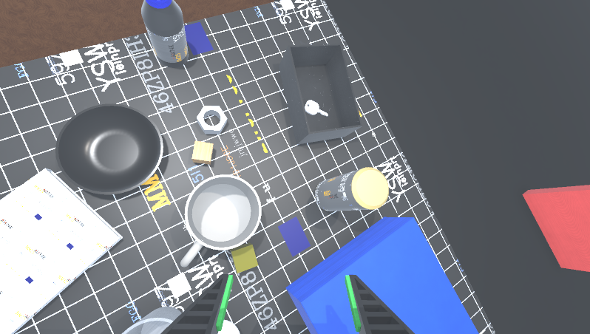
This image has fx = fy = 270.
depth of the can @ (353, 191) 0.329 meters
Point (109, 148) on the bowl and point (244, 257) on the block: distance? 0.241 meters
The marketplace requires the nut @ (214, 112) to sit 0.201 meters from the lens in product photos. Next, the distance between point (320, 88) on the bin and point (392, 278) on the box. 0.331 meters
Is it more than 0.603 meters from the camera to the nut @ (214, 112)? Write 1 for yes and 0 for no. 0
